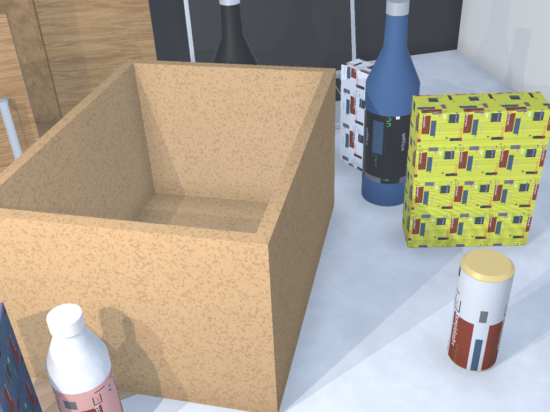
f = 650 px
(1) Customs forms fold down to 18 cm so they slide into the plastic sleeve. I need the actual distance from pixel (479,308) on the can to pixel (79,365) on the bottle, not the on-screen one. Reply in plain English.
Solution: A string stretched from pixel (479,308) on the can to pixel (79,365) on the bottle would measure 39 cm.
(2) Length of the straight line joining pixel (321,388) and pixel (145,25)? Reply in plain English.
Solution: Going straight from pixel (321,388) to pixel (145,25) covers 77.4 cm.
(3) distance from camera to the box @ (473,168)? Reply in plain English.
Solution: The scene depth at the box @ (473,168) is 82.5 cm.
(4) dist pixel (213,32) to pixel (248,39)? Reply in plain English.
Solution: A straight line from pixel (213,32) to pixel (248,39) would be 7.3 cm long.
